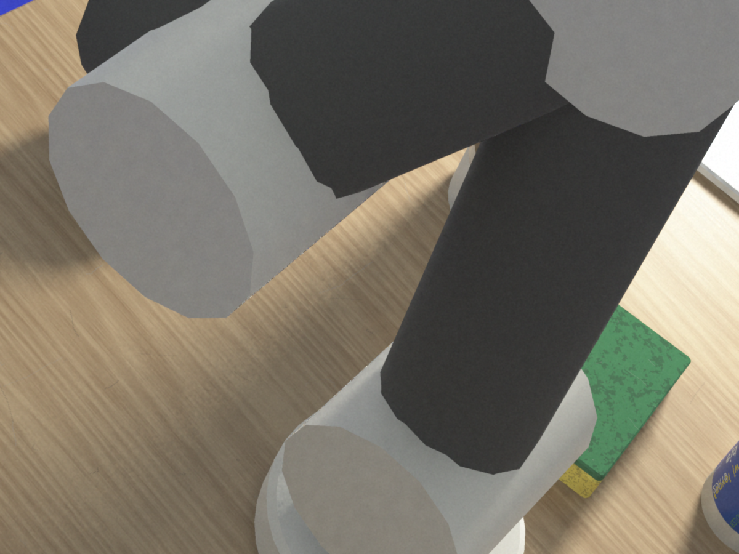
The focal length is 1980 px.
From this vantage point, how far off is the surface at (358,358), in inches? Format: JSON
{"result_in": 42.9}

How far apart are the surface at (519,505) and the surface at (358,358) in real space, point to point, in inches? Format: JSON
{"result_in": 7.7}

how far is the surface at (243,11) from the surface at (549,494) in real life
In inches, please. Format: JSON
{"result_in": 16.6}

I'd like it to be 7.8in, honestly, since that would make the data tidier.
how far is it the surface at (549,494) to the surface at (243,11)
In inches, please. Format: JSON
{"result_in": 16.6}

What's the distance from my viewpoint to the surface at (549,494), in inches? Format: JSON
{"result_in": 42.3}

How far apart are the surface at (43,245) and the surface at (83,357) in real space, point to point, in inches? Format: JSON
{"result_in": 2.9}

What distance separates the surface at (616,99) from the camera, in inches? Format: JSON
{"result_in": 26.3}

